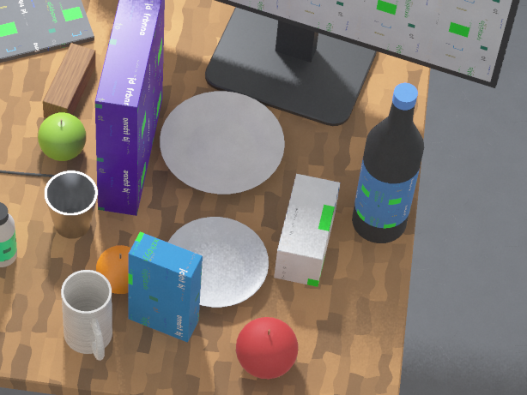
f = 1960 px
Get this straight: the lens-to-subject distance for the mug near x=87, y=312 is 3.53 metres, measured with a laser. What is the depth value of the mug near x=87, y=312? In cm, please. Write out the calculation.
Depth ~ 353.0 cm (as stated)
So the depth is 353.0 cm.
